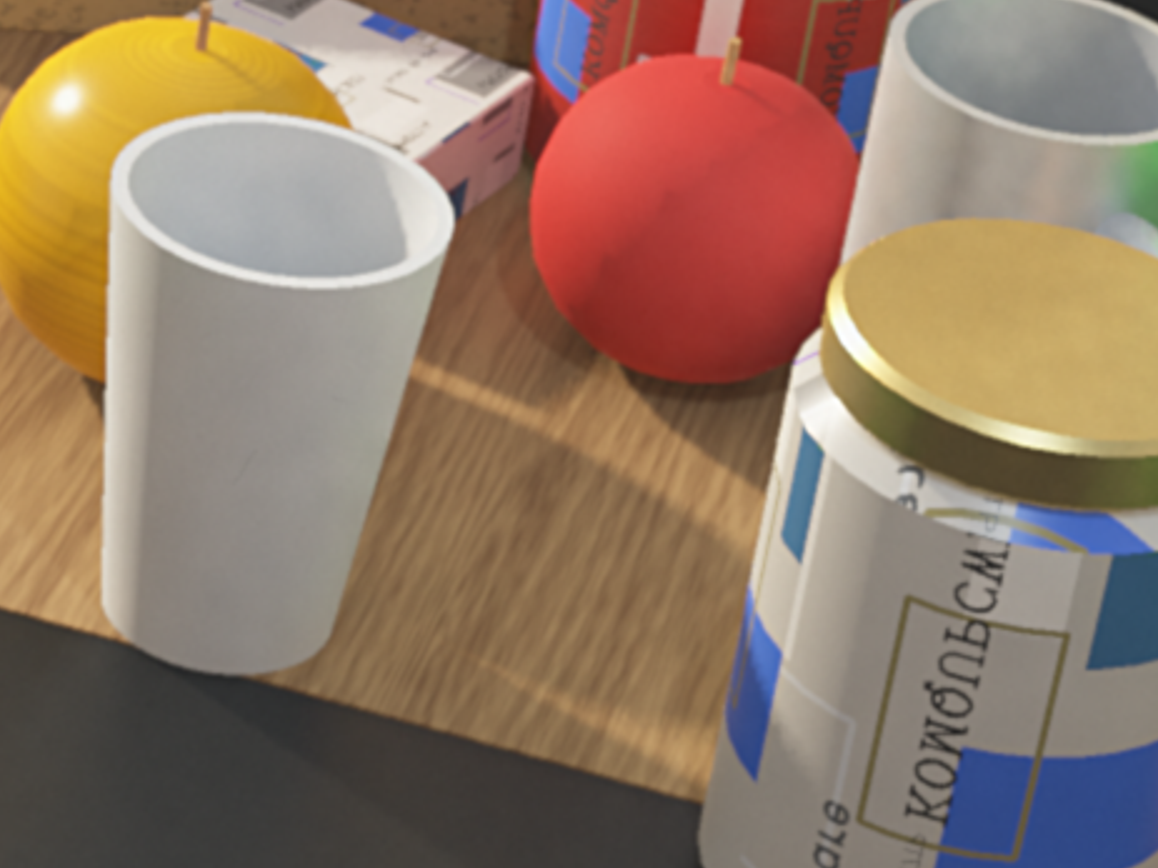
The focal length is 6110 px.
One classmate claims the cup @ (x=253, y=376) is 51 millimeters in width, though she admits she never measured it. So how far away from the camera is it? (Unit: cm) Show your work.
Physical size ≈ 5.6 cm
Opposite edges: (109, 389), (402, 396)
Size in pixels = √((402 − 109)² + (396 − 389)²) = 293 px
Distance from the camera = focal length × physical size ÷ size in pixels = 6110 × 5.6 ÷ 293 = 116.8 cm
